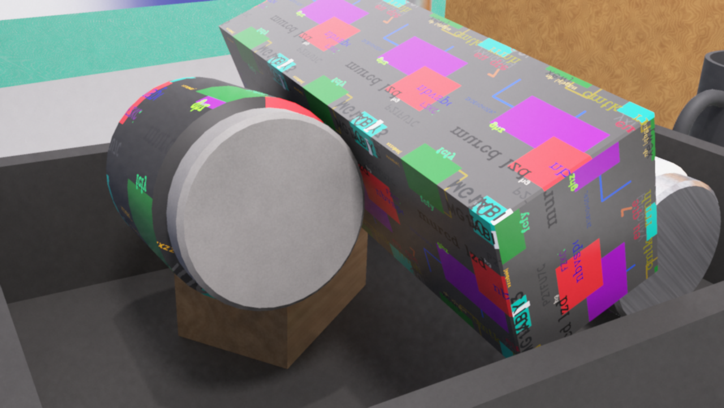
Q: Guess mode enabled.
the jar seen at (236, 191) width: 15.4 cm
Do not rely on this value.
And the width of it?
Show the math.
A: Depth ~ 28.5 cm
Edges: (186, 284), (279, 98)
Span in pixels = sqrt((279 - 186)**2 + (284 - 98)**2) = 208 px
Focal length ~ 770 px
Physical span = depth * span in pixels / focal length = 28.5 * 208 / 770 = 7.7 cm
